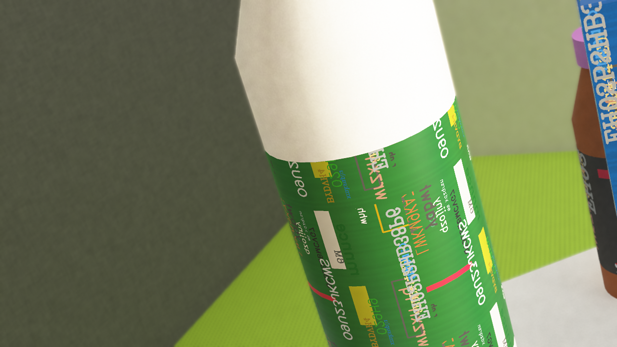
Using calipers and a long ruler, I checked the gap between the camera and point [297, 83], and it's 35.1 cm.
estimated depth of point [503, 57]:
389.7 cm
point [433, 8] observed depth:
36.9 cm
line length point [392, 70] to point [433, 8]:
3.4 cm
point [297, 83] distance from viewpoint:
35.1 cm
